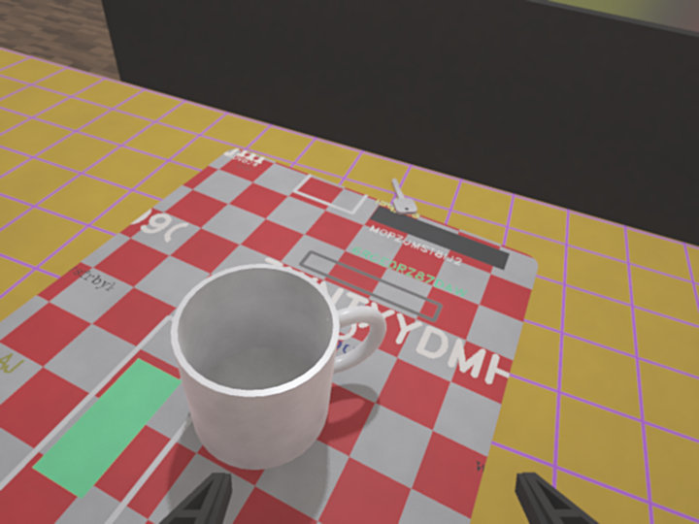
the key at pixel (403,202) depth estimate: 463 mm
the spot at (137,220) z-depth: 412 mm
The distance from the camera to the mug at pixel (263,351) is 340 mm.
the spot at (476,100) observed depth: 687 mm
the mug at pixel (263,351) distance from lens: 340 mm
